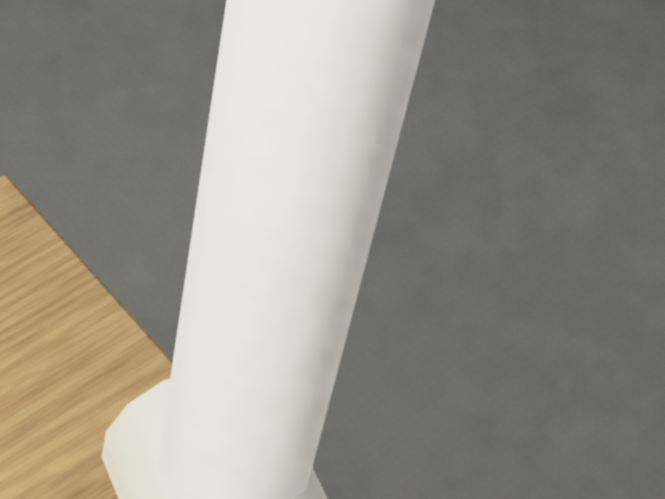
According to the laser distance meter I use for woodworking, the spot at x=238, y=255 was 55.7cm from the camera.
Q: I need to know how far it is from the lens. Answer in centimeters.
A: 55.7cm
